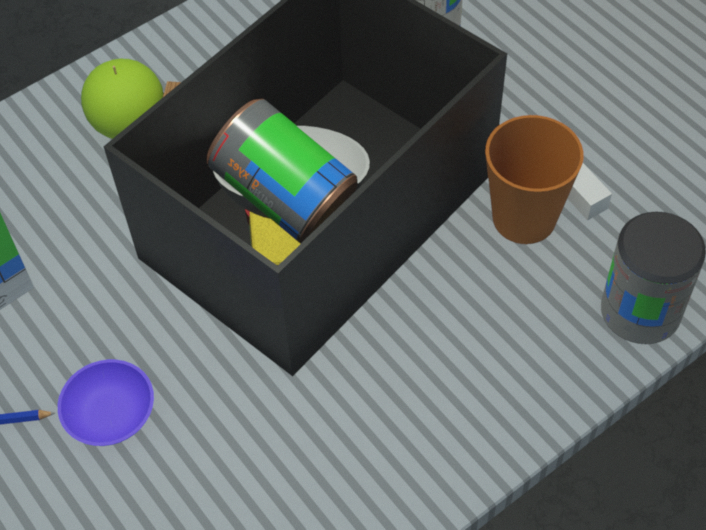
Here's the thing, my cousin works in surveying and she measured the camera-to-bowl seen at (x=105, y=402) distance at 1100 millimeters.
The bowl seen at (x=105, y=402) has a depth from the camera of 1100 millimeters.
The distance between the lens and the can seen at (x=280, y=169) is 1005 millimeters.
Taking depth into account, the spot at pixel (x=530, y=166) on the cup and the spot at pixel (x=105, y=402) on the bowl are 462 millimeters apart.
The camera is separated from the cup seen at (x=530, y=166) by 1189 millimeters.
